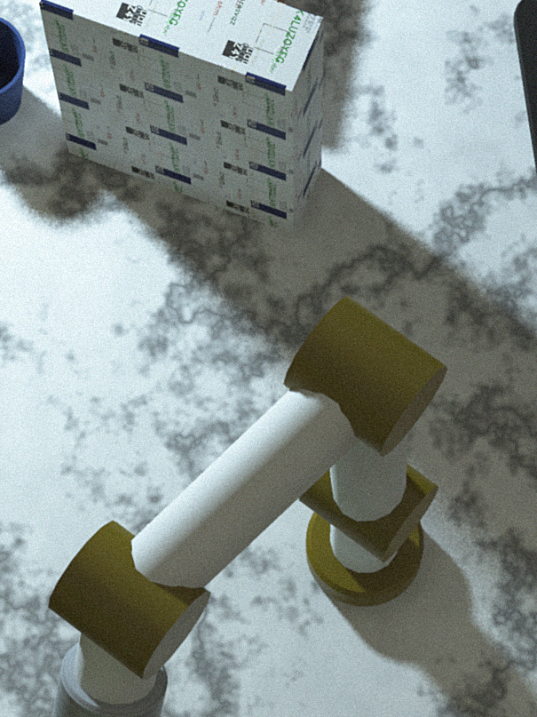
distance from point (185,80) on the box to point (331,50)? roughly 30 cm
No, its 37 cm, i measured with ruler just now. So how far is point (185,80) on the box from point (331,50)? 37 cm
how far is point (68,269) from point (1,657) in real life It comes to 40 cm.
